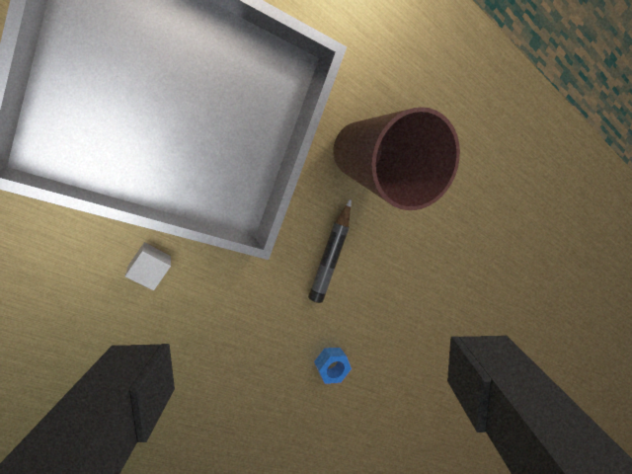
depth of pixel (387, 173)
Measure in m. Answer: 0.353 m.
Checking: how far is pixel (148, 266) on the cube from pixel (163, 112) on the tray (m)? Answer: 0.12 m.
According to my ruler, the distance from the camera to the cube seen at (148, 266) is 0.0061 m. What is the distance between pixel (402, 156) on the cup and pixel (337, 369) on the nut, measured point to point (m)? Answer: 0.234 m.
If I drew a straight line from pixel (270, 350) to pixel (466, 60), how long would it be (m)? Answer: 0.344 m.
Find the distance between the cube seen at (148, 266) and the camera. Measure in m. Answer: I think there's been a mix-up: it looks like 0.308 m, not 0.0061 m.
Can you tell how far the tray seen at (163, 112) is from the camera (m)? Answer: 0.3 m.
